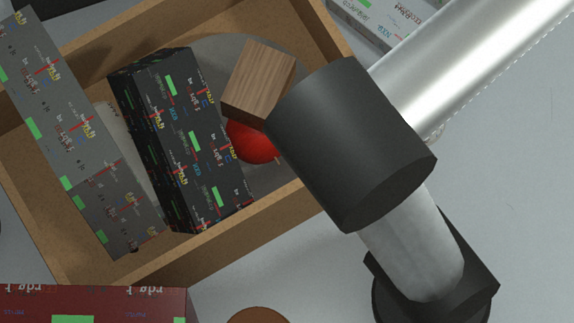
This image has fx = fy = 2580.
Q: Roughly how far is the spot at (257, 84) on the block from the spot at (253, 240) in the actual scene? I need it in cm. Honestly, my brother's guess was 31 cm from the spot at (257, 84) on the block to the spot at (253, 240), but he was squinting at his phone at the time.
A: about 17 cm
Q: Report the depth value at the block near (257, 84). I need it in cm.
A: about 262 cm
